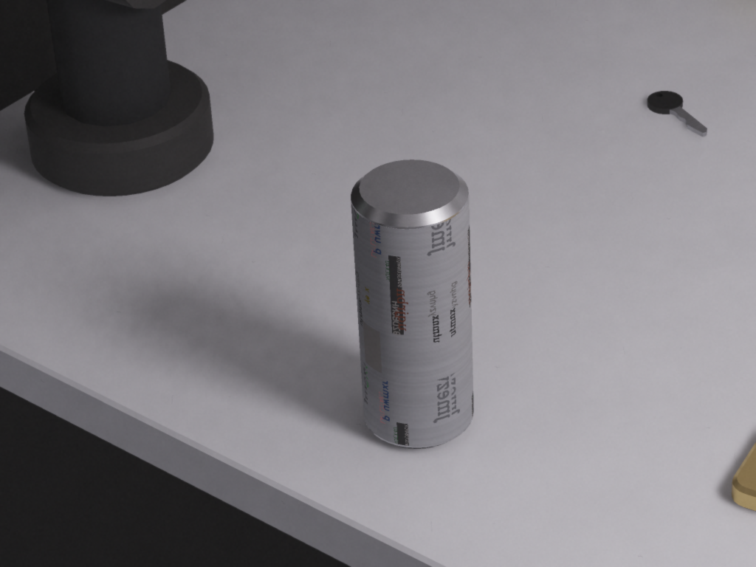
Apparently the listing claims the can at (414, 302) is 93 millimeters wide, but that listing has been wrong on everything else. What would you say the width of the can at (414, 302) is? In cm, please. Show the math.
Distance: about 99.8 cm
Edge pixels: (357, 307), (471, 300)
Span in pixels = sqrt((471 - 357)^2 + (307 - 300)^2) = 114 px
Focal length: about 2180 px
Actual span = distance * span in pixels / focal length = 99.8 * 114 / 2180 = 5.2 cm
